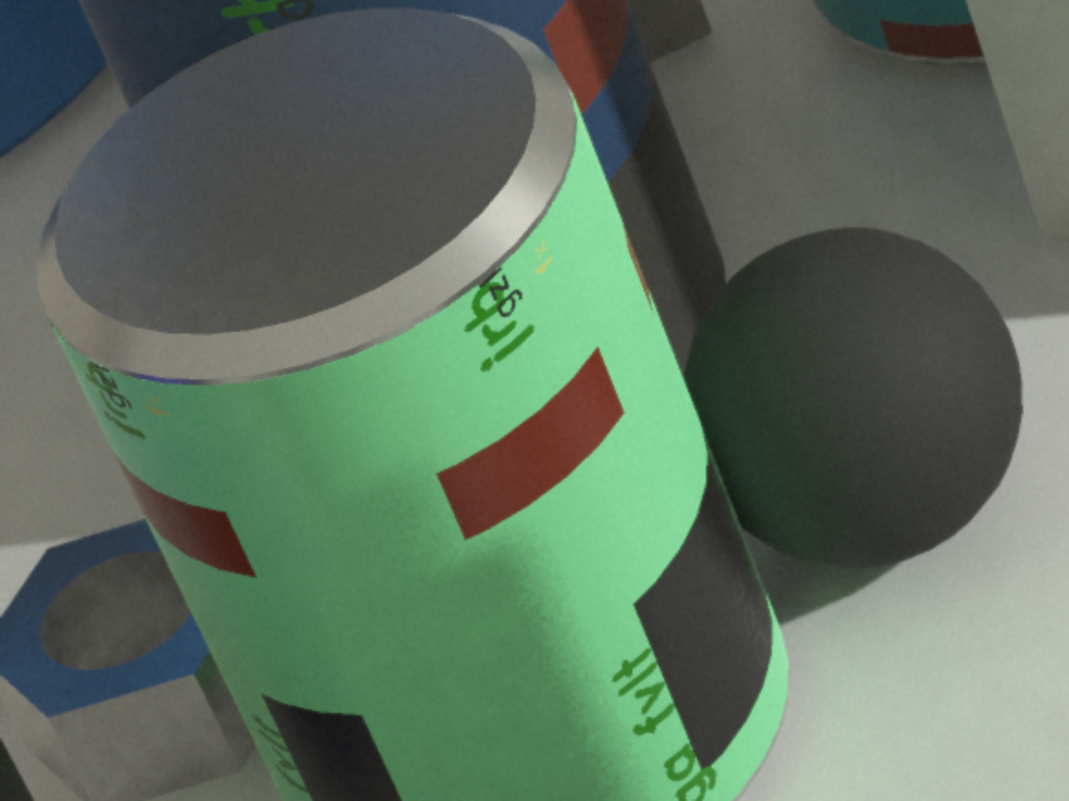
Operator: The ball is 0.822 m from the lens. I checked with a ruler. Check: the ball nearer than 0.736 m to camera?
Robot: No.
